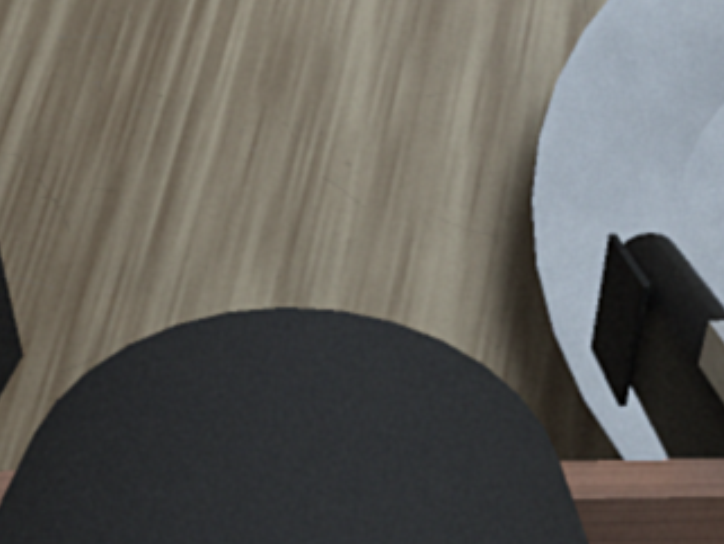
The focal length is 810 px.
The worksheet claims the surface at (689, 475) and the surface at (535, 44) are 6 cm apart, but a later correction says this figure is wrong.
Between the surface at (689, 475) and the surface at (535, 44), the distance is 17 cm.
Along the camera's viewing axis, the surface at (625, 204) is 22 cm out.
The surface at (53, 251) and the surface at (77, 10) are 8 cm apart.
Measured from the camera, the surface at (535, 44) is 24 cm away.
